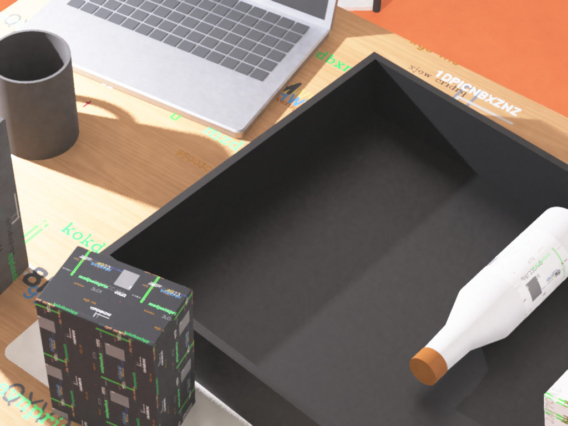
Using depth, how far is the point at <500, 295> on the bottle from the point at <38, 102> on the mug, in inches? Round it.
20 in

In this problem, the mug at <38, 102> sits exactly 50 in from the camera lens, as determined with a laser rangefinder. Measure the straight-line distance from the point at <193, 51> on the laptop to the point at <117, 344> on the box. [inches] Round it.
Straight line: 20 in.

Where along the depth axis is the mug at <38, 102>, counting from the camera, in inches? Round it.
That's 50 in.

